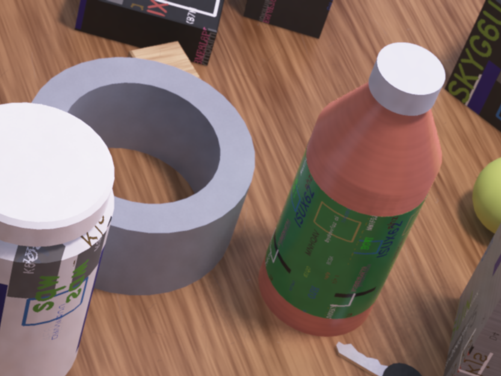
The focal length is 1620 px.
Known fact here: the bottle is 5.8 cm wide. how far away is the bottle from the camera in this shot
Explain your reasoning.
Real size = 5.8 cm (your figure)
Endpoints: (300, 161), (417, 216)
Size in the image = sqrt((417 - 300)^2 + (216 - 161)^2) = 129 px
Distance from the camera = focal length * real size / size in the image = 1620 * 5.8 / 129 = 72.8 cm
